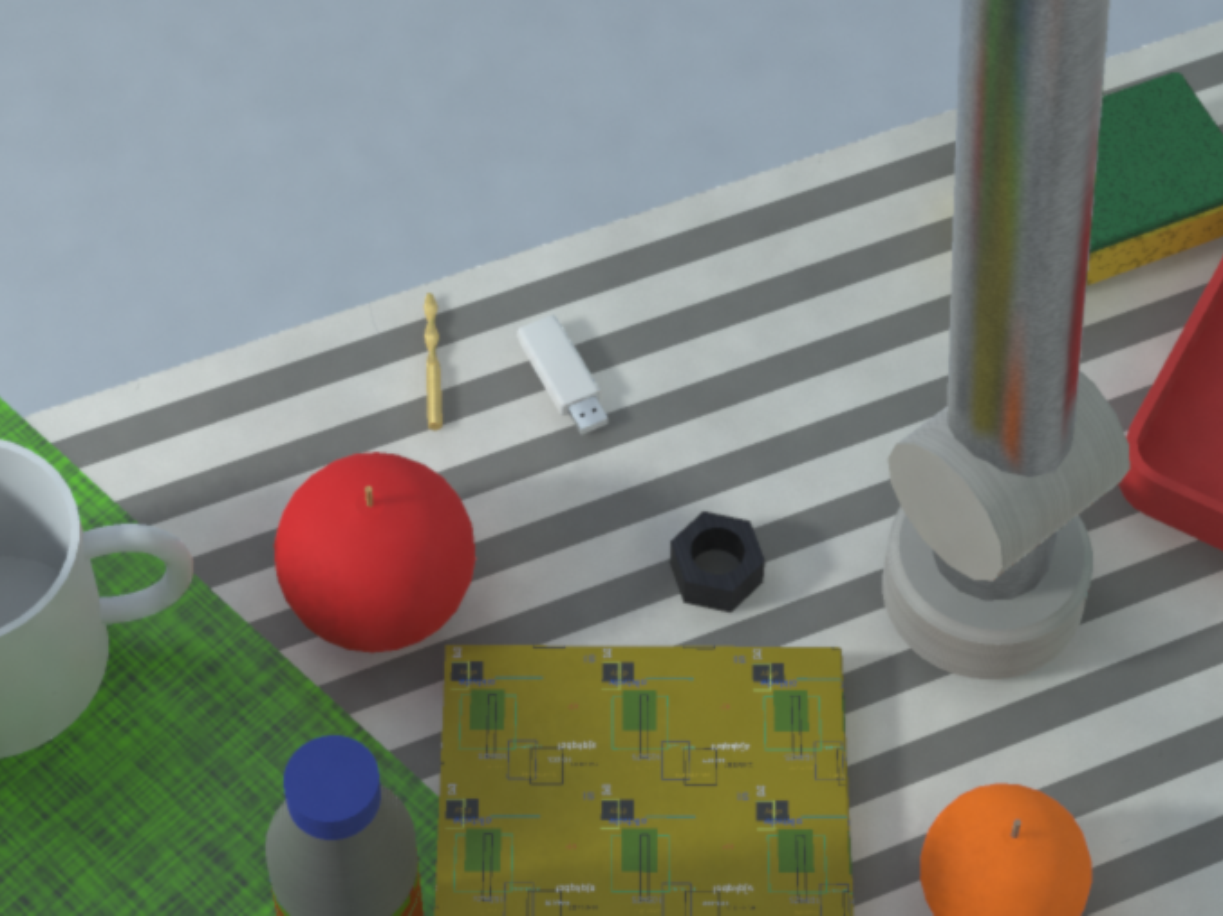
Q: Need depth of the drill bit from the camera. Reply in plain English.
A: Approximately 1.26 m.
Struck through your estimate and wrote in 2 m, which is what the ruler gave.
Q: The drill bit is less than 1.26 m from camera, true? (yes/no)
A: no
